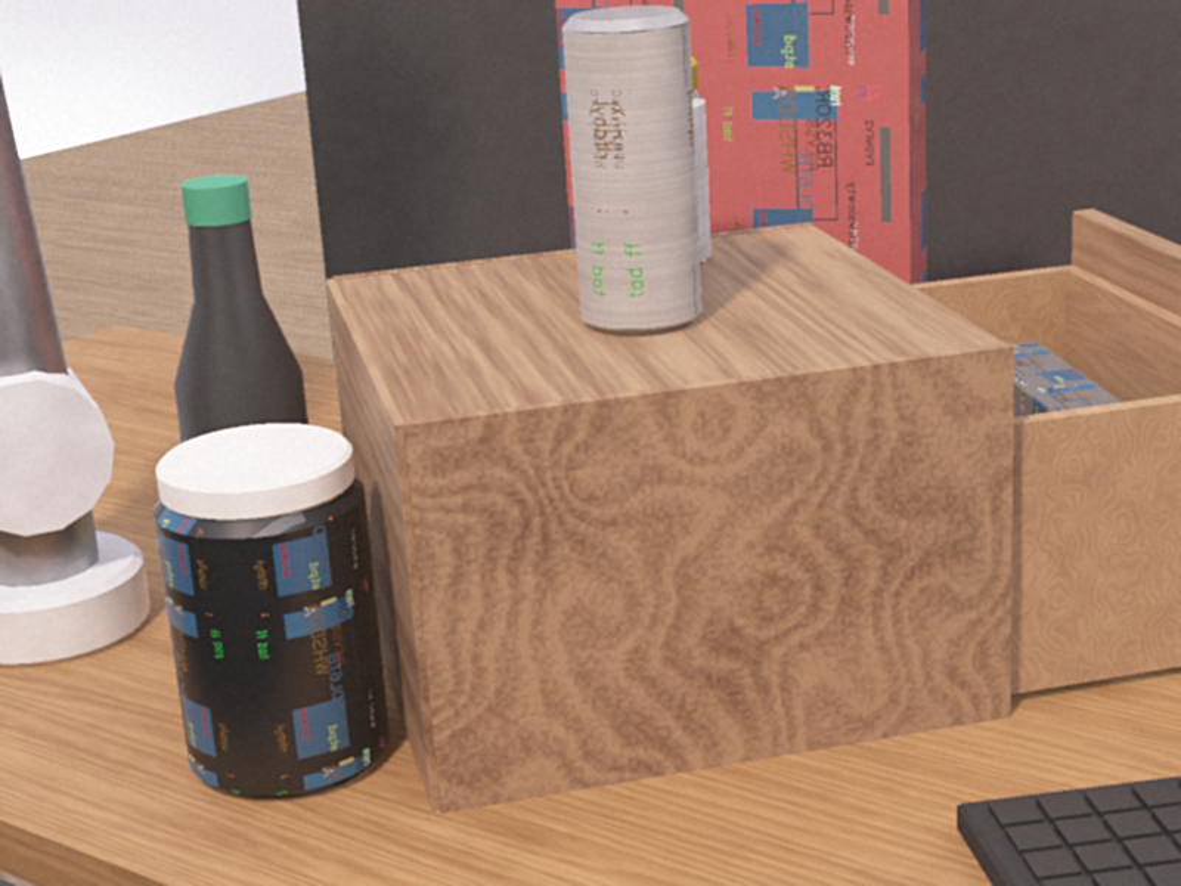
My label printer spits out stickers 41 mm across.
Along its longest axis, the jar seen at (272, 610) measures 156 mm.
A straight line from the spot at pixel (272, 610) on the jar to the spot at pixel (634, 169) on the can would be 234 mm long.
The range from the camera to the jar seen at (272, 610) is 796 mm.
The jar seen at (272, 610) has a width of 84 mm.
